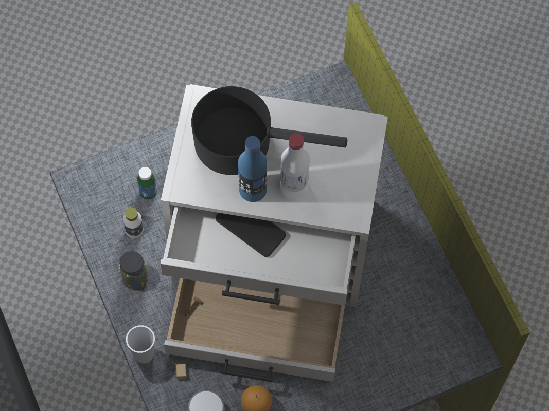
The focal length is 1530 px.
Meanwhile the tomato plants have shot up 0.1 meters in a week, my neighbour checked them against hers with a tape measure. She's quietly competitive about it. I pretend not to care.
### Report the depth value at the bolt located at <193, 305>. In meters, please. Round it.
3.6 meters

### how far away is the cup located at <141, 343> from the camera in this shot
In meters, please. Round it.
3.6 meters

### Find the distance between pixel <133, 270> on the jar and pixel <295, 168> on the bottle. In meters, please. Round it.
0.6 meters

